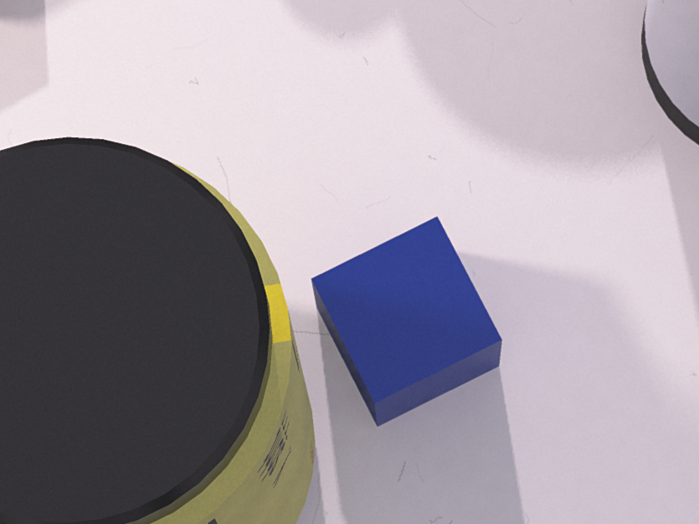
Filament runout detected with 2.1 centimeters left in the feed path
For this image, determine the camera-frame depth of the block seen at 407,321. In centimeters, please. 72.8 centimeters or so.
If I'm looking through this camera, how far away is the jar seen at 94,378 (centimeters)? That's 60.7 centimeters.
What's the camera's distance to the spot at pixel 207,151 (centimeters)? 77.4 centimeters.
